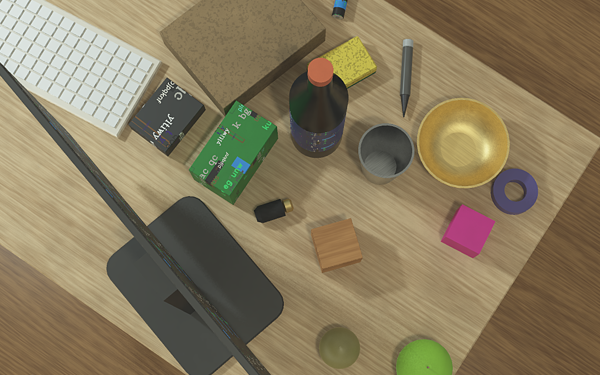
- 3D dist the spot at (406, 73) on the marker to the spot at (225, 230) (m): 0.35
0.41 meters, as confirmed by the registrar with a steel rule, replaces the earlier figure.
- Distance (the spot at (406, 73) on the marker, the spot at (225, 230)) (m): 0.41
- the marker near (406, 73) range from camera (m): 1.67
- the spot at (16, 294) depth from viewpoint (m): 2.56
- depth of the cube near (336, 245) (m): 1.56
